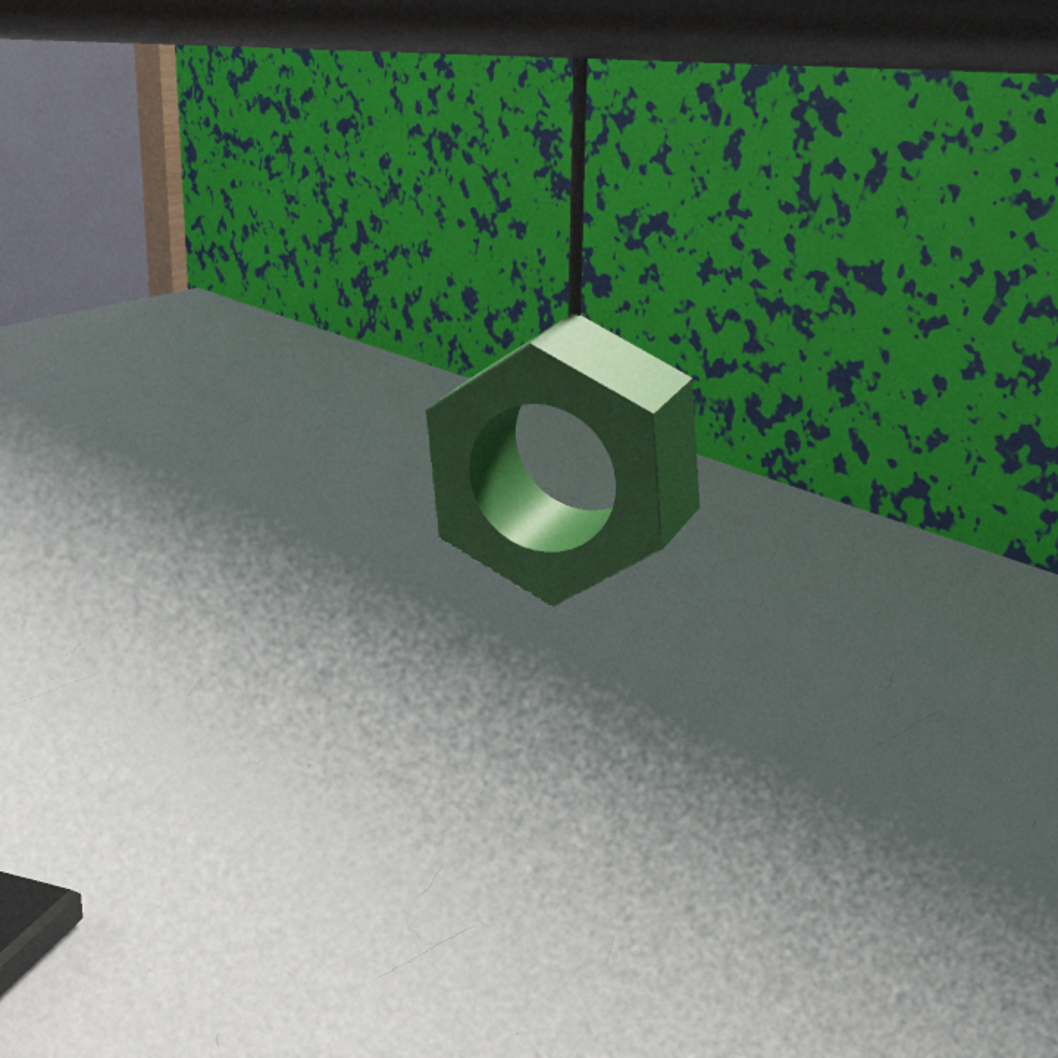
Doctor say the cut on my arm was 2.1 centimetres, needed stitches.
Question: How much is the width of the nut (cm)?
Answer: 4.7 centimetres.

